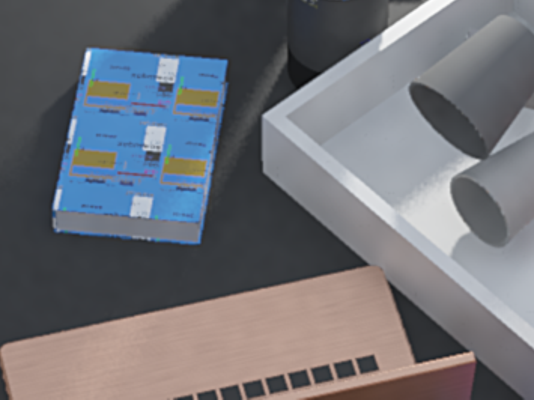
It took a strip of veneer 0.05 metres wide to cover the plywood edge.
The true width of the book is 0.13 metres.
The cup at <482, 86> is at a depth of 2.85 metres.
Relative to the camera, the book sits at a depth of 2.93 metres.
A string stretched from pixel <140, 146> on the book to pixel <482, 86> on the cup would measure 0.3 metres.
